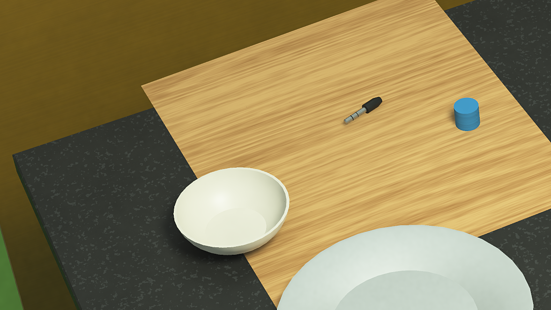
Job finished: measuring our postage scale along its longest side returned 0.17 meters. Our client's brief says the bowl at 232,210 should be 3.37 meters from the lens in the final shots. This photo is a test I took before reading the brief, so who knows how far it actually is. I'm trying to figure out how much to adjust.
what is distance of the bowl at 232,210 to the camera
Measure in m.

2.49 meters

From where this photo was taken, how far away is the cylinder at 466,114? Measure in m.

2.53 meters

